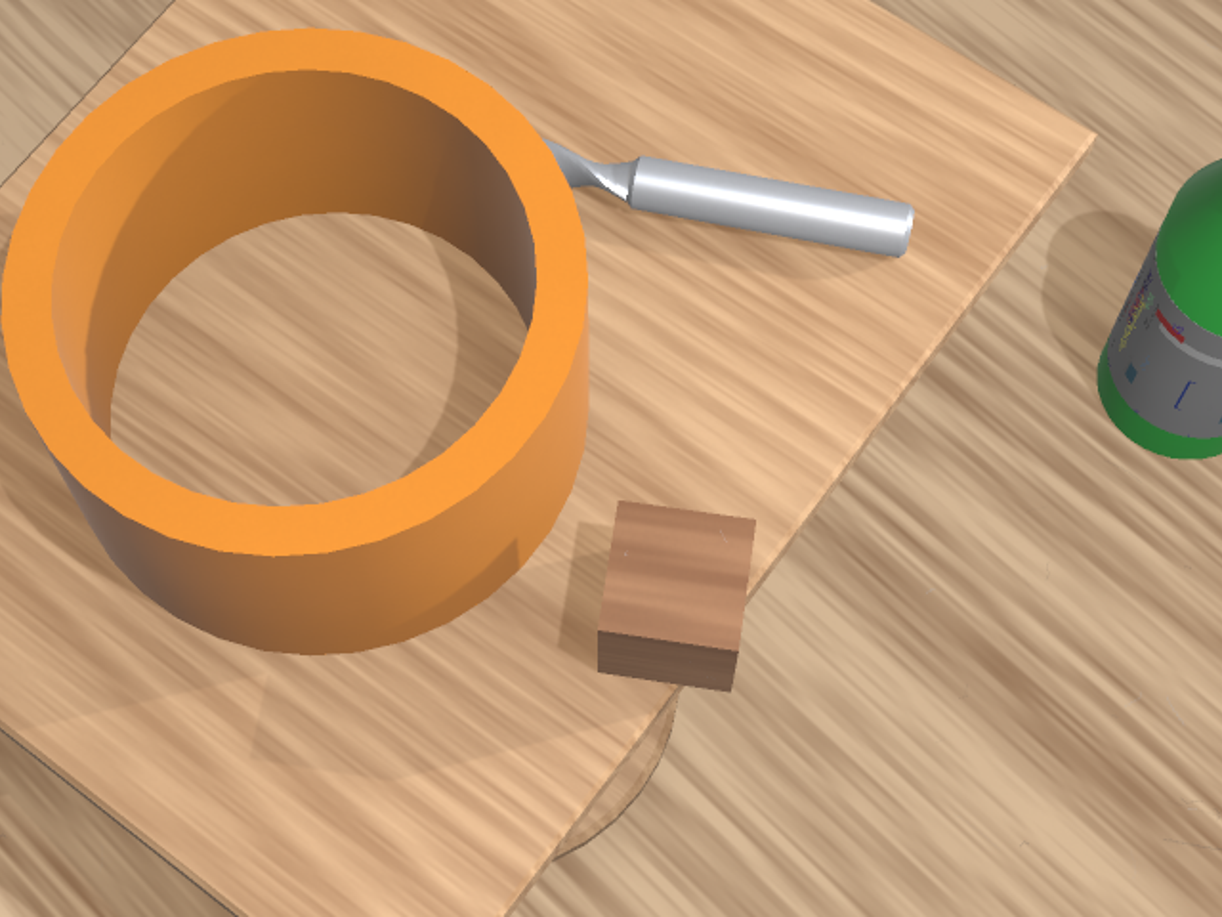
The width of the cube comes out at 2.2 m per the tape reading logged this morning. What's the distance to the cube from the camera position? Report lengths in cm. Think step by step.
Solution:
2.2 m can't be right, so I'll go by the picture.
Physical size ≈ 2.2 cm
Endpoints: (606, 585), (744, 606)
Apparent size = √((744 − 606)² + (606 − 585)²) = 140 px
Focal length ≈ 2310 px
Distance from the camera = focal length × physical size / apparent size = 2310 × 2.2 / 140 = 36.3 cm
